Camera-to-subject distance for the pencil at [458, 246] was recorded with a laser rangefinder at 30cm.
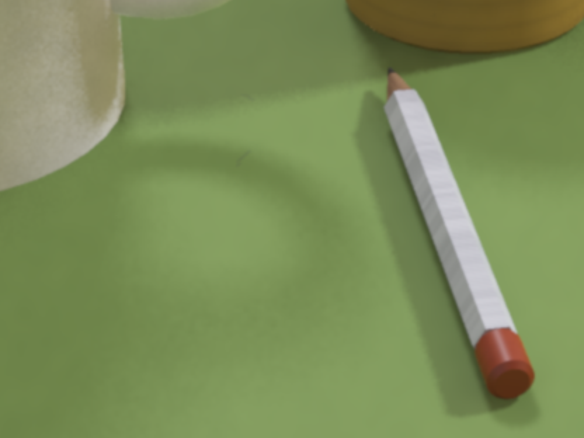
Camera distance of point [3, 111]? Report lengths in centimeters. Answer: Point [3, 111] is at a depth of 32.1 centimeters.
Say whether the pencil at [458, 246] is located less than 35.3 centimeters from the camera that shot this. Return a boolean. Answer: True
